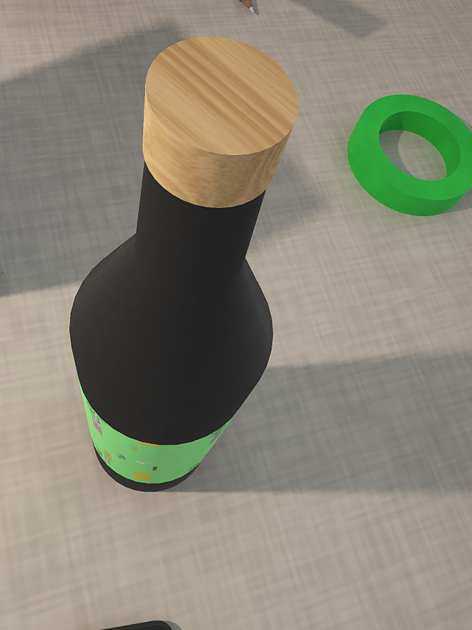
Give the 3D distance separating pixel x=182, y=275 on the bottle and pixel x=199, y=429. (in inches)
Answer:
Measured in 3D, the distance from pixel x=182, y=275 on the bottle to pixel x=199, y=429 is 3 inches.
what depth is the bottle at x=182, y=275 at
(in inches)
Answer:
In camera coordinates, the bottle at x=182, y=275 has a depth of 6 inches.
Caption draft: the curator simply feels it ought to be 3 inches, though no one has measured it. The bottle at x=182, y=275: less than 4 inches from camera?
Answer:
Nope.
